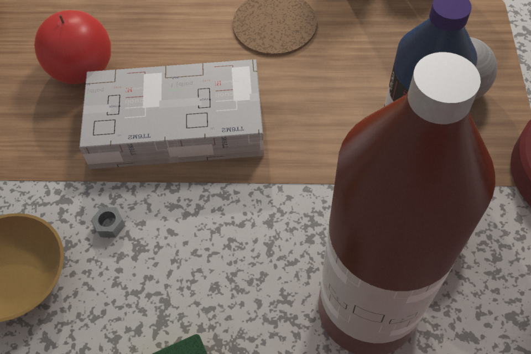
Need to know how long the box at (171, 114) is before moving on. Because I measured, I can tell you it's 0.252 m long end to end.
It's 0.252 m long.
